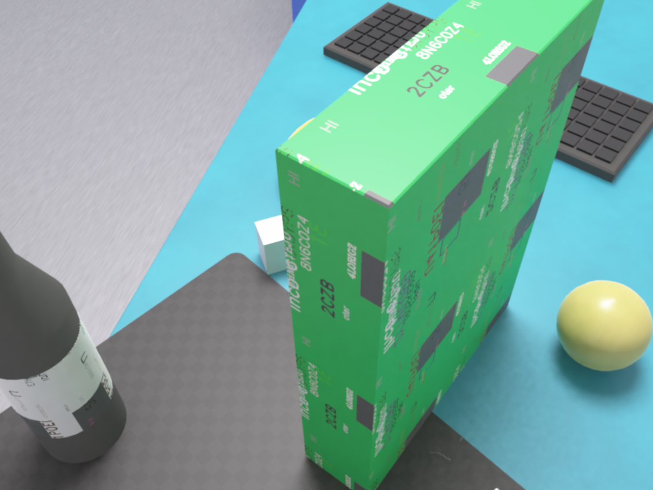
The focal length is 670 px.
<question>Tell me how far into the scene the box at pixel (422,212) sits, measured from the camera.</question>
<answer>26.6 cm.</answer>
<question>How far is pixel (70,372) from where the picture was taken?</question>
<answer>40 cm.</answer>
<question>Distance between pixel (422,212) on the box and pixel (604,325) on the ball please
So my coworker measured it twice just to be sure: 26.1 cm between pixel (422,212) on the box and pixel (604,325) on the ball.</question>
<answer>26.1 cm.</answer>
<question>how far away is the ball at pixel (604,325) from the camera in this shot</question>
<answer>46.3 cm.</answer>
